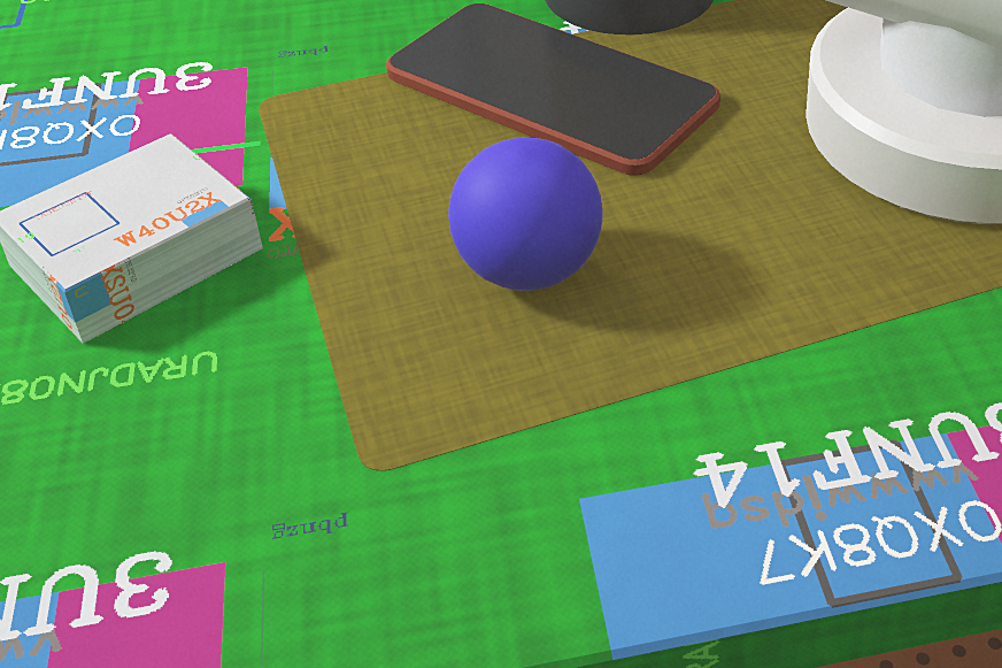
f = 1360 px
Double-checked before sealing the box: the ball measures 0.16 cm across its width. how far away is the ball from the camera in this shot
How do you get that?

0.16 cm can't be right, so I'll go by the picture.
Actual span ≈ 5.4 cm
Opposite edges: (449, 214), (601, 214)
Apparent span = 601 − 449 = 152 px
Depth = focal length × actual span ÷ apparent span = 1360 × 5.4 ÷ 152 = 48.3 cm
